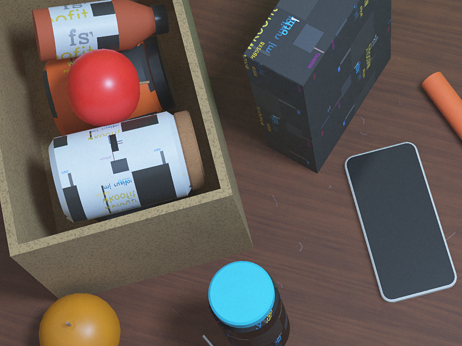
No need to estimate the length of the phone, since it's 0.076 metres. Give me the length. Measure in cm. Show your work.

Actual size = 7.6 cm (from the question)
So the length is 7.6 cm.
